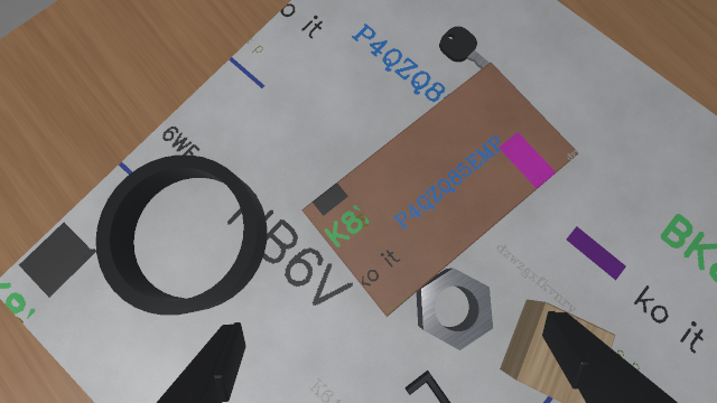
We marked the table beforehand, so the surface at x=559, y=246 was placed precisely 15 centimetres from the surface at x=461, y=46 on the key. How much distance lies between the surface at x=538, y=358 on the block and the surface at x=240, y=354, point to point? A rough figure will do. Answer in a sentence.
The direct distance between the surface at x=538, y=358 on the block and the surface at x=240, y=354 works out to 16 centimetres.
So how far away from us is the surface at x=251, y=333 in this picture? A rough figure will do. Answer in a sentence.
The surface at x=251, y=333 has a depth from the camera of 24 centimetres.
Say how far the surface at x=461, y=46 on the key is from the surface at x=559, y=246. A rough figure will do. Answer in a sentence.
A string stretched from the surface at x=461, y=46 on the key to the surface at x=559, y=246 would measure 15 centimetres.
